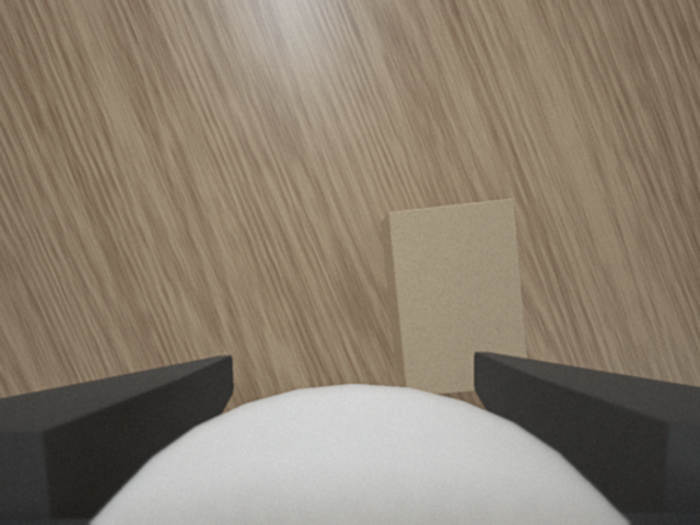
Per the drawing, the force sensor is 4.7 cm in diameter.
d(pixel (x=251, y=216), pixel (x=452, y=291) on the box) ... 17.2 cm
